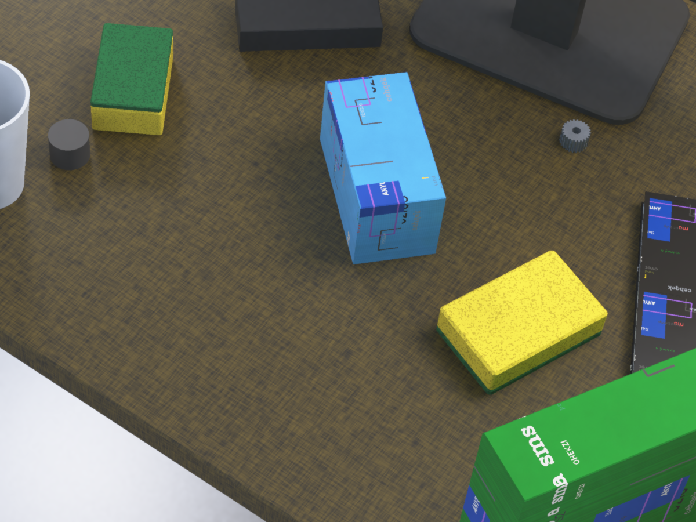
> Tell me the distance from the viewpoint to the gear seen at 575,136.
Roughly 156.2 cm.
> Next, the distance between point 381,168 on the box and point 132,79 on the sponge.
Roughly 23.6 cm.
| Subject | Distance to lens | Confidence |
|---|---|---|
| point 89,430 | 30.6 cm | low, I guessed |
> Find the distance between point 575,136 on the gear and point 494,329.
Roughly 22.7 cm.
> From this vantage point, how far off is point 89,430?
Roughly 221 cm.
